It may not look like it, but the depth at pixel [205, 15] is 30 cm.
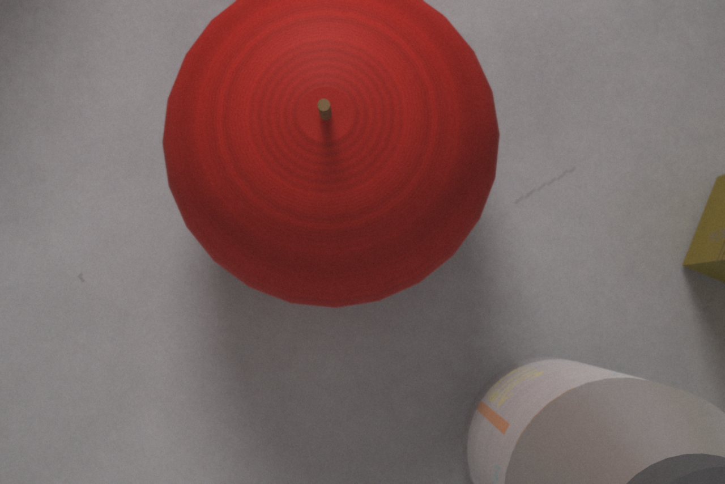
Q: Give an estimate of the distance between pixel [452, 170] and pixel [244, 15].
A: Approximately 5.8 cm.
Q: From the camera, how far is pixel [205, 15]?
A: 30 cm.
